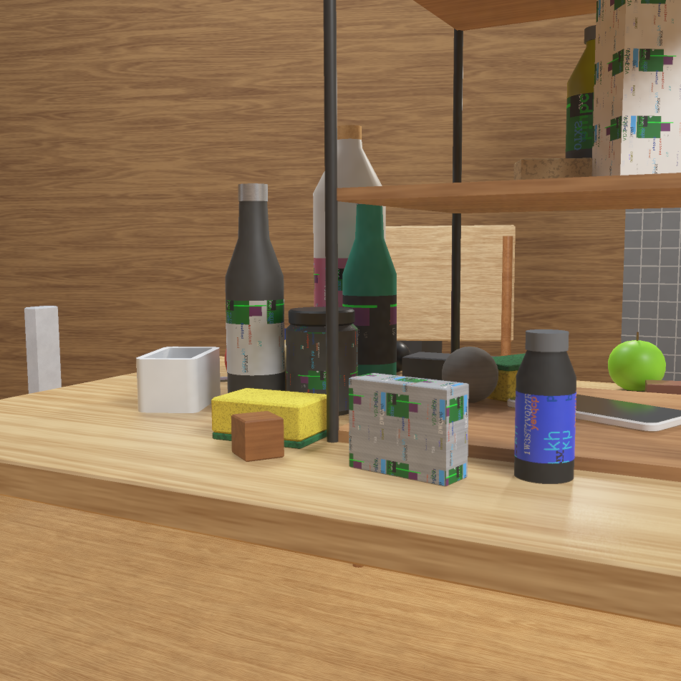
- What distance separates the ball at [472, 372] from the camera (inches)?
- about 31.4 in
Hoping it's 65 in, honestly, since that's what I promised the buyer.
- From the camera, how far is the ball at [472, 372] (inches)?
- about 31.4 in
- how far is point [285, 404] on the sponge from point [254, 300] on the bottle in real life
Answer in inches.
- about 6.5 in
